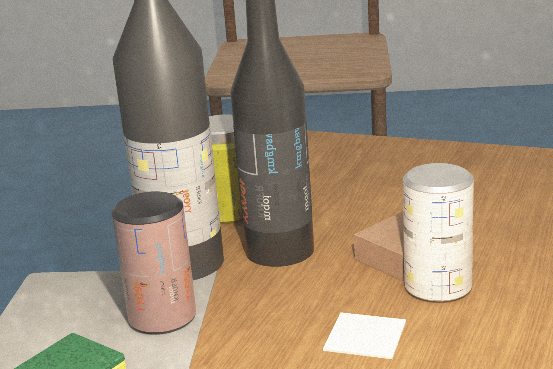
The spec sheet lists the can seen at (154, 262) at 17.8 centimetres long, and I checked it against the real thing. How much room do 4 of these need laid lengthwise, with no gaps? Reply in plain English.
It works out to 71.2 centimetres.

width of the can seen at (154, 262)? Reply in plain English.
8.6 centimetres

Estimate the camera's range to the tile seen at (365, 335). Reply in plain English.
The camera is 112.2 centimetres from the tile seen at (365, 335).

